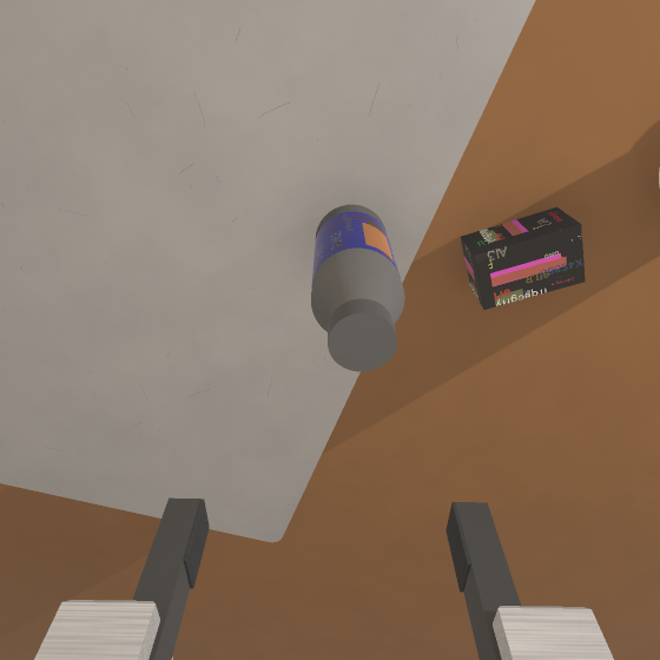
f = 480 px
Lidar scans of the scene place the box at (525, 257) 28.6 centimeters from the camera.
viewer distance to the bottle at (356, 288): 21.7 centimeters
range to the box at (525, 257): 28.6 centimeters
